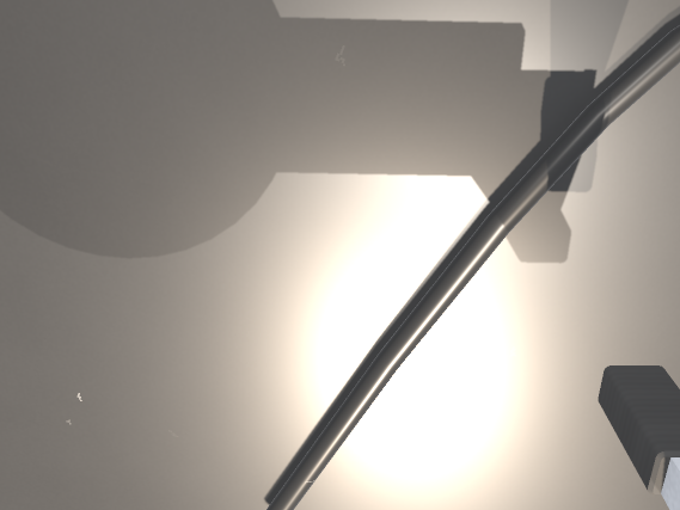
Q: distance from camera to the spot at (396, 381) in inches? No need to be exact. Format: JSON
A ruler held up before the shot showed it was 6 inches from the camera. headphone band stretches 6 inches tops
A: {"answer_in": 6}
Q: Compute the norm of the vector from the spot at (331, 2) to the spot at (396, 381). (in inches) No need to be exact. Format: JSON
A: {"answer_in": 3}
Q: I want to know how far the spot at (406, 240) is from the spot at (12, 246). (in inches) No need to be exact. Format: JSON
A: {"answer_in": 3}
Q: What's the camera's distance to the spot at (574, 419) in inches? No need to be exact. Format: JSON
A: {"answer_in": 6}
